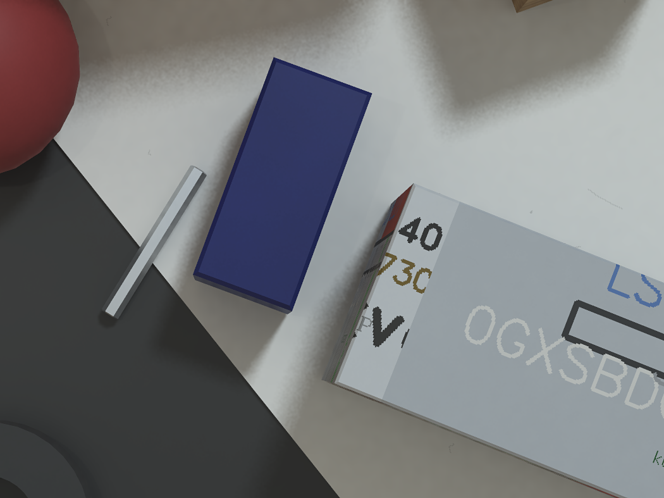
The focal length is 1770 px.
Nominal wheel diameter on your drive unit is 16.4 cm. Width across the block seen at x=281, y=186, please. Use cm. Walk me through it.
Distance from the camera ≈ 53.3 cm
Edge pixels: (232, 168), (331, 204)
Span in pixels = √((331 - 232)² + (204 - 168)²) = 105 px
Actual span = distance from the camera × span in pixels / focal length = 53.3 × 105 / 1770 = 3.2 cm
